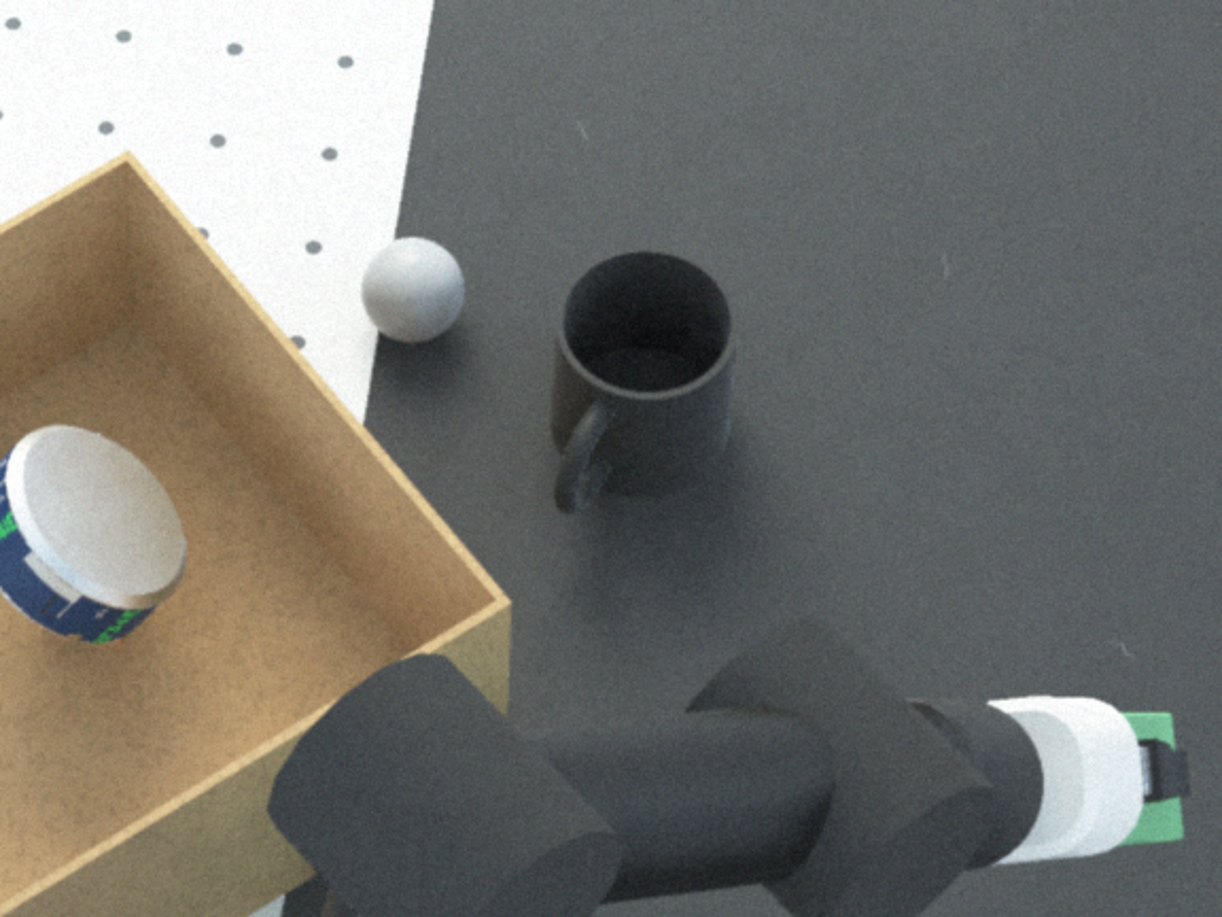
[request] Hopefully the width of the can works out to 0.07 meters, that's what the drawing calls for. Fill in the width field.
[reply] 0.08 meters wide.
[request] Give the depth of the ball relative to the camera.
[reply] Depth: 2.95 meters.
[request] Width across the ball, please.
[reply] It's about 0.04 meters across.
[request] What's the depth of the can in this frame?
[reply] 2.83 meters, roughly.
